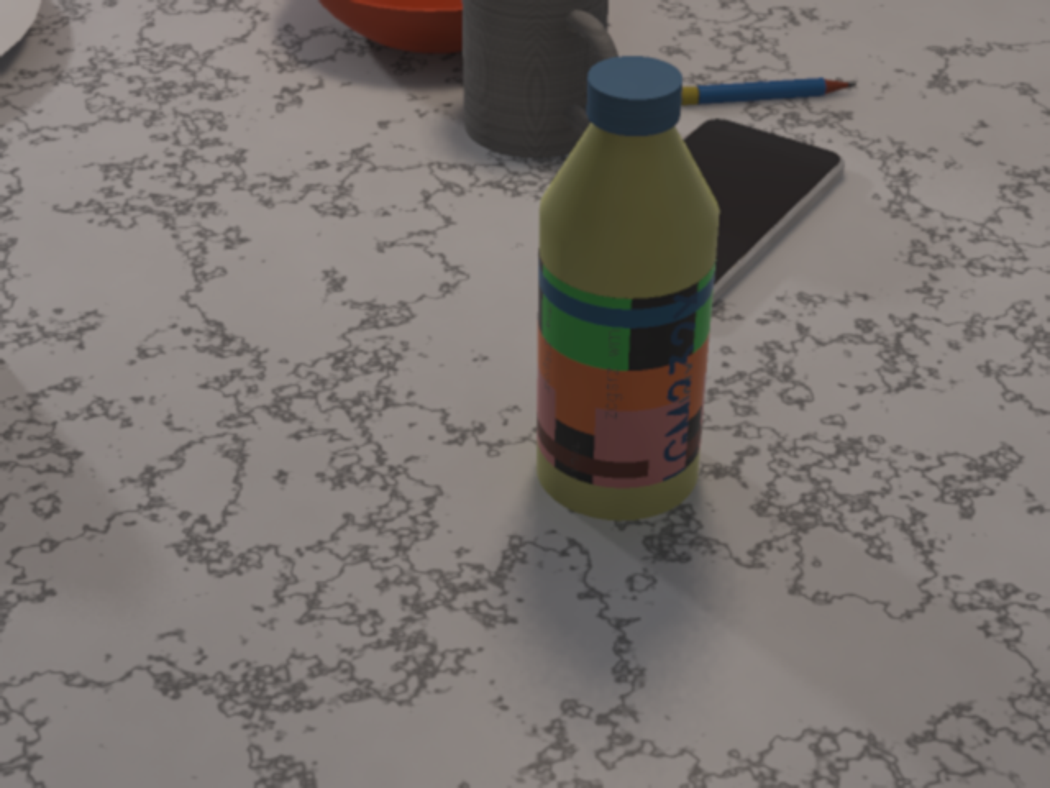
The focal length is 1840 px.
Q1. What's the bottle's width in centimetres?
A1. 5.8

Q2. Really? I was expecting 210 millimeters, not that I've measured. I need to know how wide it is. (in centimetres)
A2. 5.8

